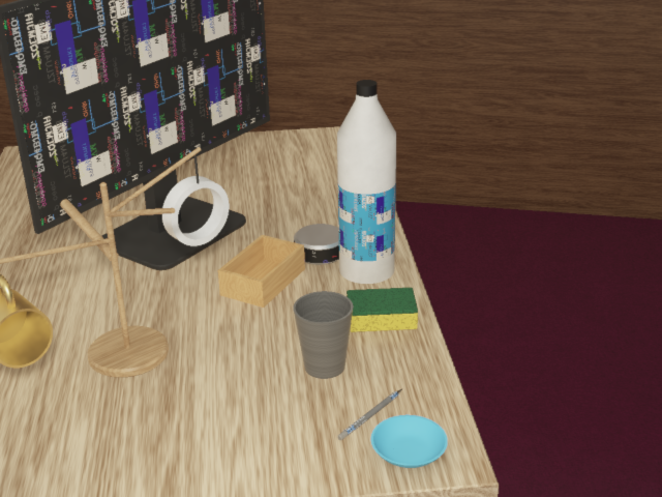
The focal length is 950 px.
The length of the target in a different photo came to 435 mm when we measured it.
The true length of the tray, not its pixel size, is 143 mm.
